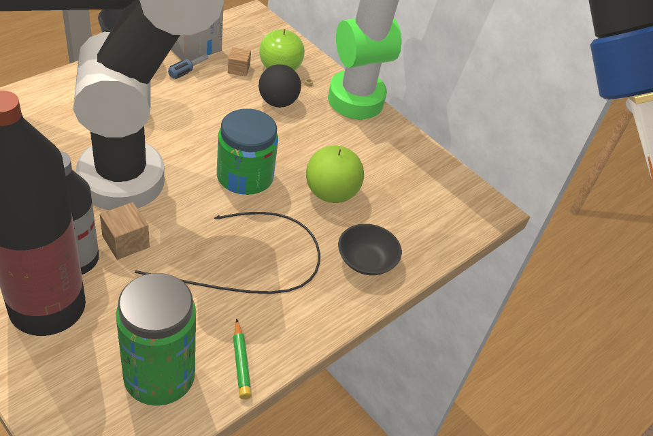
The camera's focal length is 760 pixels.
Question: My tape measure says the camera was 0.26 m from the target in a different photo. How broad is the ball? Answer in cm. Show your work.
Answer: Distance from the camera: about 117.4 cm
Edge pixels: (264, 70), (294, 100)
Apparent span = sqrt((294 - 264)^2 + (100 - 70)^2) = 42 px
Actual span = distance from the camera * apparent span / focal length = 117.4 * 42 / 760 = 6.5 cm
